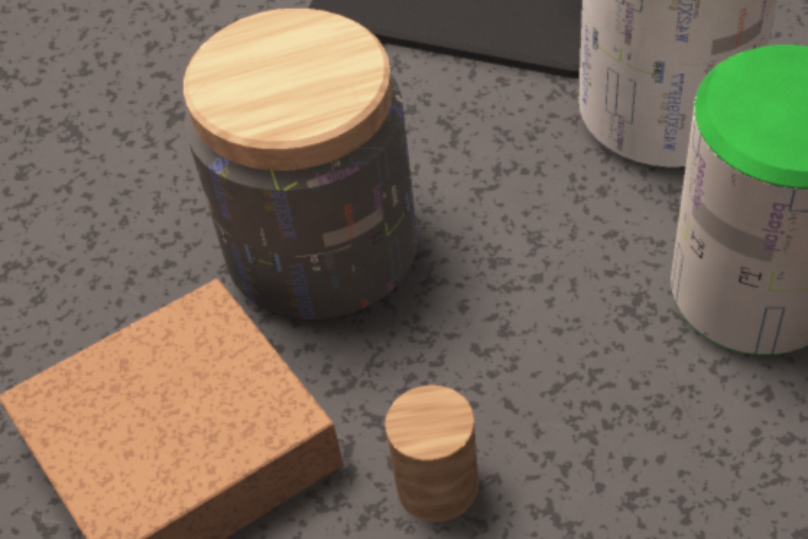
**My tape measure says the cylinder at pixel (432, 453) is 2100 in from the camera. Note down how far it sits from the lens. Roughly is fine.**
Roughly 18 in. The 2100 in figure must have the wrong number or unit.

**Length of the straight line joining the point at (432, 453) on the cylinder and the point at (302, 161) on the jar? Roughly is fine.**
Approx. 5 in.

